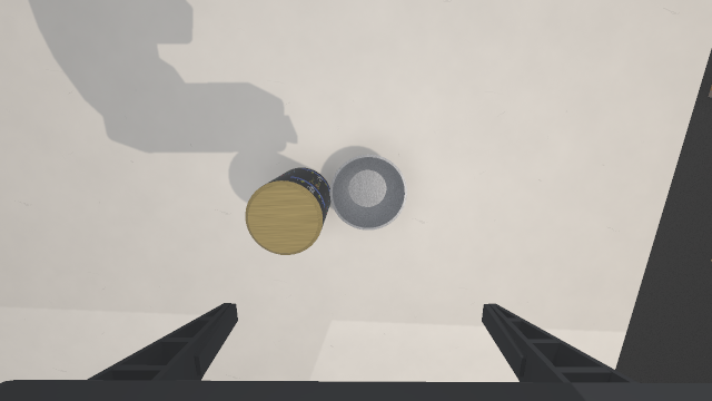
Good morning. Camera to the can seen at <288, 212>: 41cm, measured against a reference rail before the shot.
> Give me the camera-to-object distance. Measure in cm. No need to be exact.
41cm
